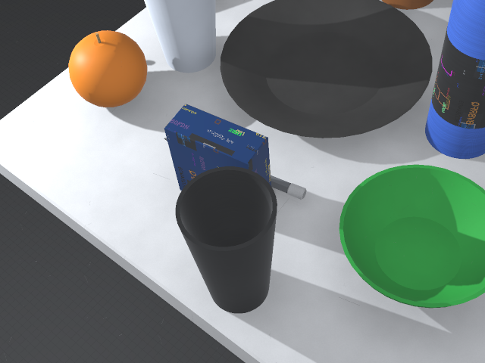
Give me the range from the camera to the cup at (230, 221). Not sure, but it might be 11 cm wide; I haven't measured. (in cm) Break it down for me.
Real size ≈ 6.0 cm
Edge pixels: (193, 257), (275, 219)
Size in pixels = √((275 - 193)² + (257 - 219)²) = 90 px
Focal length ≈ 670 px
Distance from the camera = focal length · real size / size in pixels = 670 · 6.0 / 90 = 44.7 cm
